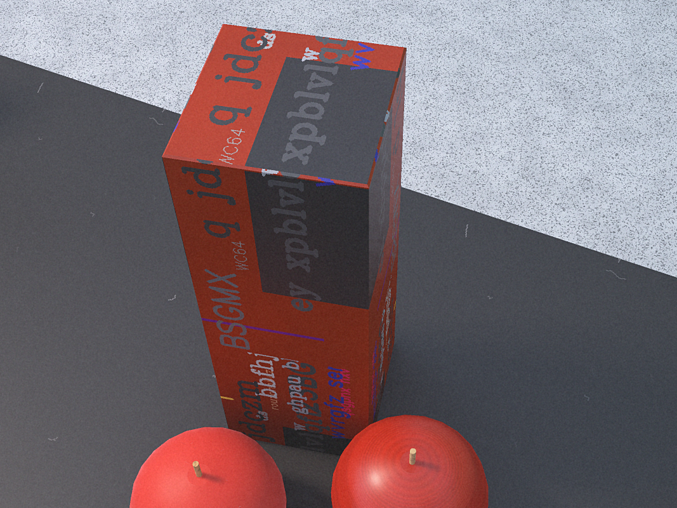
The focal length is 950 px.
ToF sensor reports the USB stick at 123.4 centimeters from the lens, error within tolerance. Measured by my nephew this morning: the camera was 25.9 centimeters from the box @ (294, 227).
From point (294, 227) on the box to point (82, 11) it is 117.6 centimeters.
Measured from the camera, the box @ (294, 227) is 25.9 centimeters away.
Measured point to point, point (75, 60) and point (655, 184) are 76 centimeters apart.
